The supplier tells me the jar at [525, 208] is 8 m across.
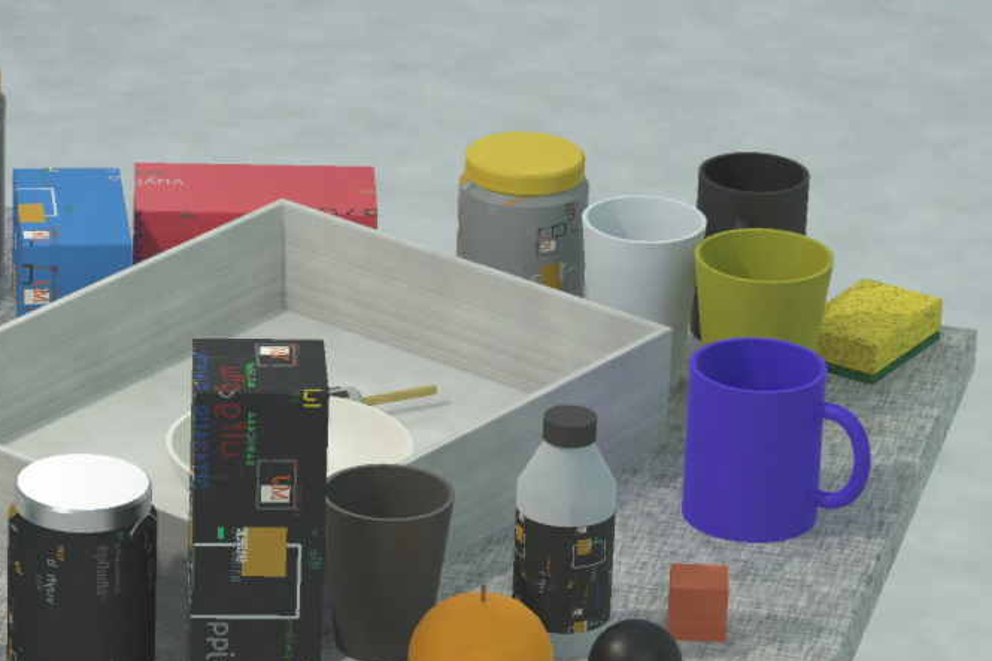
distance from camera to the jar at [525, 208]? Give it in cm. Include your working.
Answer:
8 m can't be right, so I'll go by the picture.
Real size ≈ 7.6 cm
Opposite edges: (459, 210), (581, 216)
Apparent size = sqrt((581 - 459)^2 + (216 - 210)^2) = 122 px
Focal length ≈ 6410 px
Depth = focal length * real size / apparent size = 6410 * 7.6 / 122 = 399.3 cm
